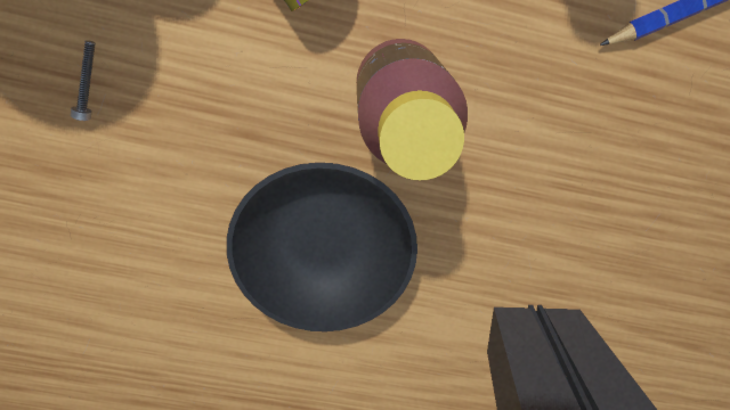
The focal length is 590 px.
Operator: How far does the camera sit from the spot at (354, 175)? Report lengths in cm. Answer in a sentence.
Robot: The range from the camera to the spot at (354, 175) is 29.7 cm.
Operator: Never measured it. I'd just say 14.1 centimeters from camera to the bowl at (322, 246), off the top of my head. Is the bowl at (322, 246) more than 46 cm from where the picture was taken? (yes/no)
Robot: No
